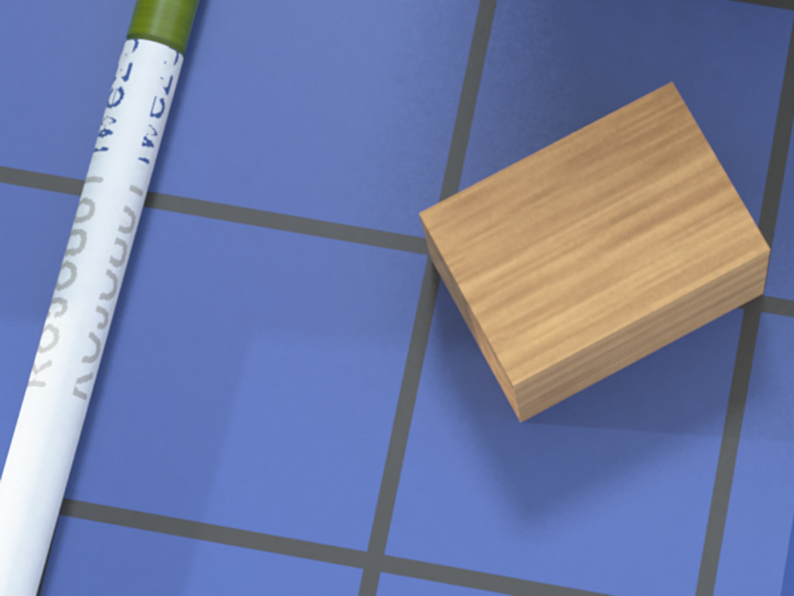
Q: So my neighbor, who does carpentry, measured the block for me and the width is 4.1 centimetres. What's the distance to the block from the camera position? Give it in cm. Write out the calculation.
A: Real size = 4.1 cm (as stated)
Edges: (465, 320), (729, 179)
Apparent size = √((729 - 465)² + (320 - 179)²) = 299 px
Focal length ≈ 2760 px
Depth = focal length × real size / apparent size = 2760 × 4.1 / 299 = 37.8 cm
